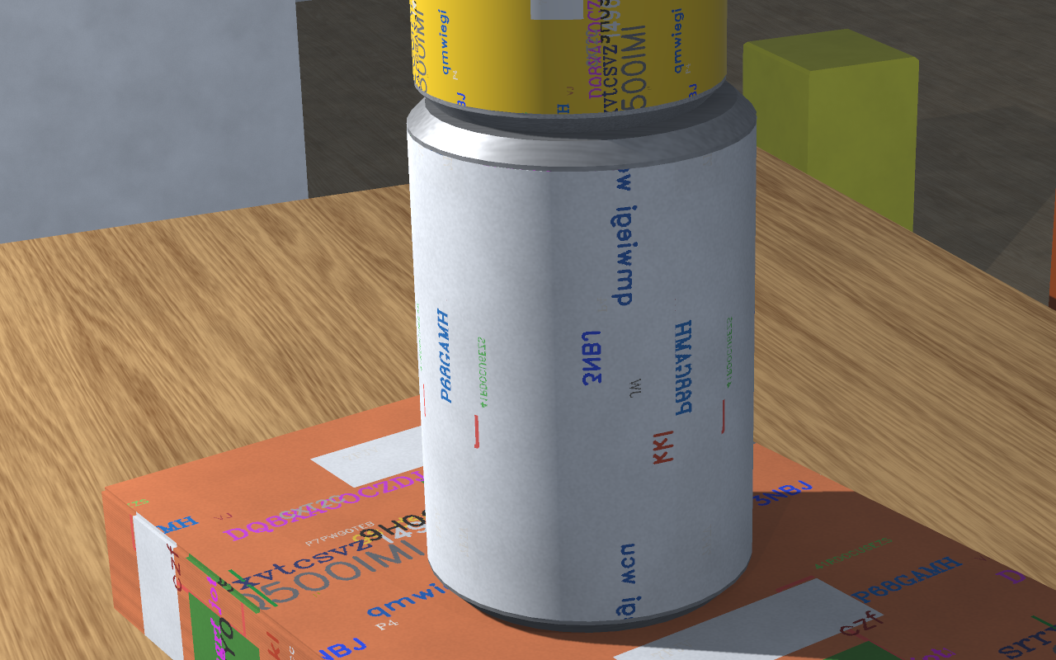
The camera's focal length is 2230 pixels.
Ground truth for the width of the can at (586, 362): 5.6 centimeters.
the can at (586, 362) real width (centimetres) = 5.6
